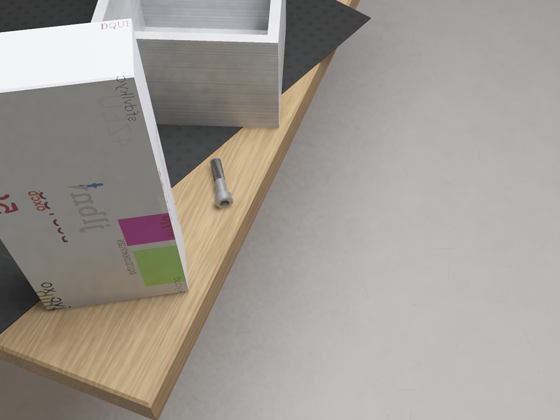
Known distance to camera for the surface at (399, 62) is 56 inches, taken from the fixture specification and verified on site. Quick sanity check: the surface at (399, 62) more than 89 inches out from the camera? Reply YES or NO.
NO
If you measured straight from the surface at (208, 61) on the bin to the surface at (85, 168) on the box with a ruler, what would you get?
6.5 inches
